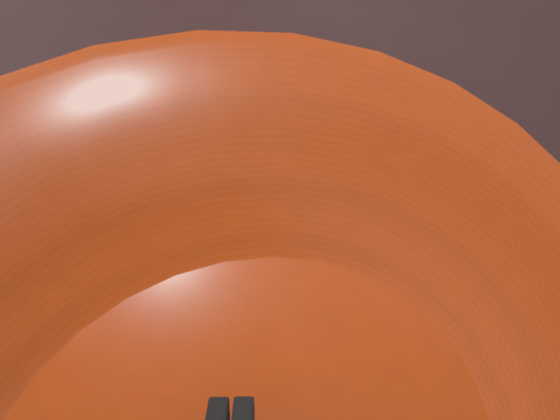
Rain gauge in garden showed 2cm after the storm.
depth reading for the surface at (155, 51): 10cm
